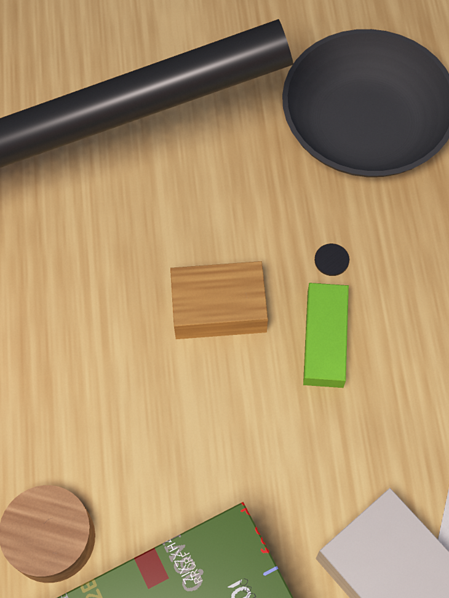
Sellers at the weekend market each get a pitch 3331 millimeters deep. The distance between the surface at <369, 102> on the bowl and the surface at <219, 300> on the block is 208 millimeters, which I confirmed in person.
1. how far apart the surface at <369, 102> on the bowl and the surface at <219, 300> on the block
208 millimeters
